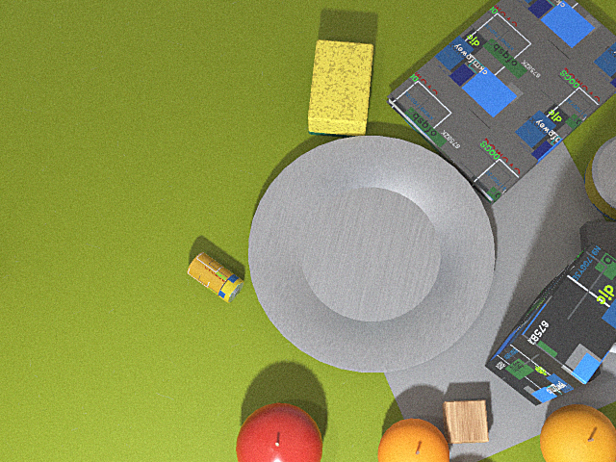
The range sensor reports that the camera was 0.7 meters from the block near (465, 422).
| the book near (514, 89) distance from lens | 0.796 meters. |
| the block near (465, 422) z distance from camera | 0.7 meters. |
